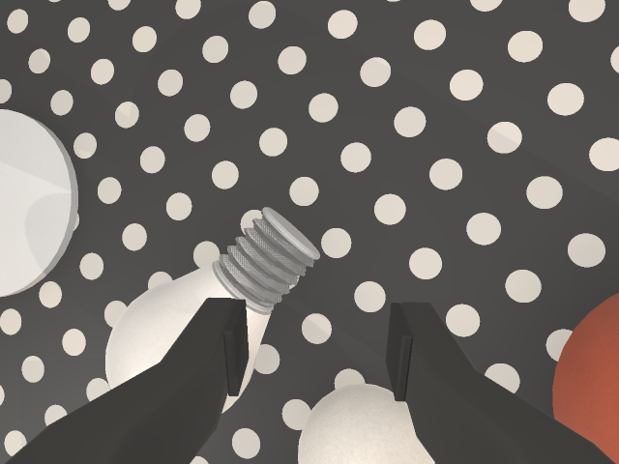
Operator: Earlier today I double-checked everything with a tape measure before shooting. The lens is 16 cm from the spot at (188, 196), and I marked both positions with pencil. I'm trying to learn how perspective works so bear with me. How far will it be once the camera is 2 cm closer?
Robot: 14 cm
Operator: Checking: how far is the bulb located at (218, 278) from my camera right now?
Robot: around 12 cm
